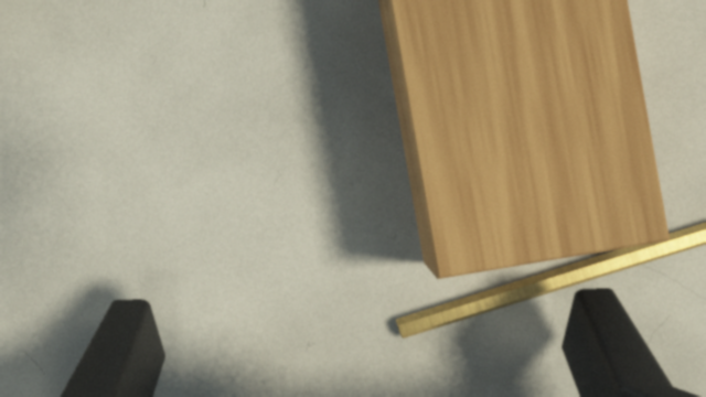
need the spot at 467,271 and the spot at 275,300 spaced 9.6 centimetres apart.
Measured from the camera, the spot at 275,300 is 13.9 centimetres away.
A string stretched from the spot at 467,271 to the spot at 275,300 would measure 5 centimetres.
